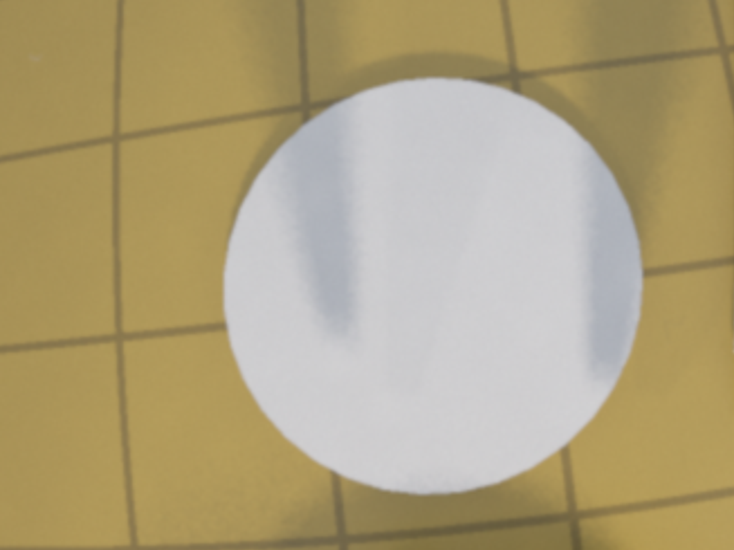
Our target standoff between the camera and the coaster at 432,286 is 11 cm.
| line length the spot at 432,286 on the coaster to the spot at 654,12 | 8.8 cm |
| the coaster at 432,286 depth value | 21.2 cm |
